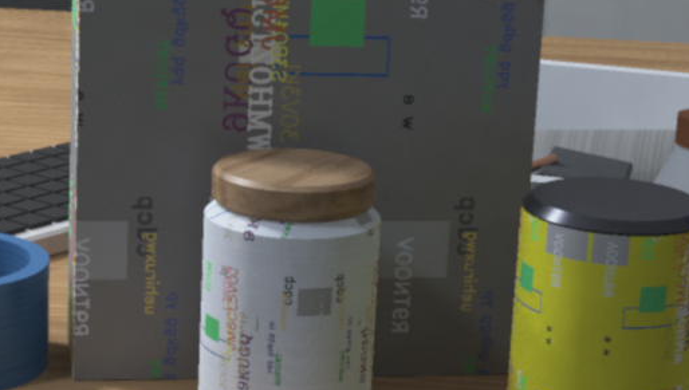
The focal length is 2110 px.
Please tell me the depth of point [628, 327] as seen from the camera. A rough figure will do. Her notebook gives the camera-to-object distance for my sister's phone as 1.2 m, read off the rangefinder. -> Around 0.8 m.
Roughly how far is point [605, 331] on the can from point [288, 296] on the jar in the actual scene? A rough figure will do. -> It comes to 0.13 m.
